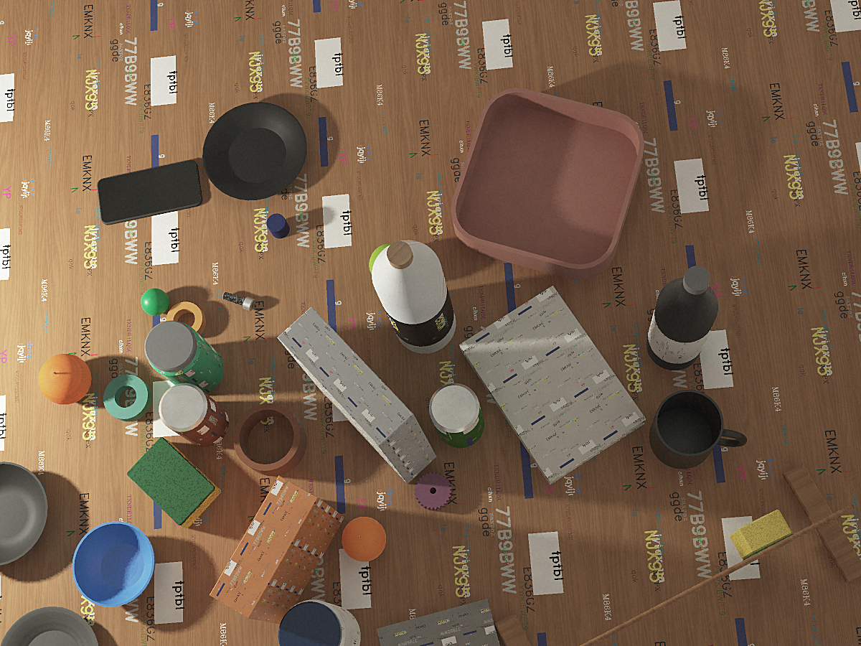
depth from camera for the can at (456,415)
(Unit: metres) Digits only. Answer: 1.61
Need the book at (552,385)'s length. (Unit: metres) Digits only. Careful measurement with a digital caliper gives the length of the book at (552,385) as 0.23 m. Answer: 0.23
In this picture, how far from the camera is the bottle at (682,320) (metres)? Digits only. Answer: 1.53
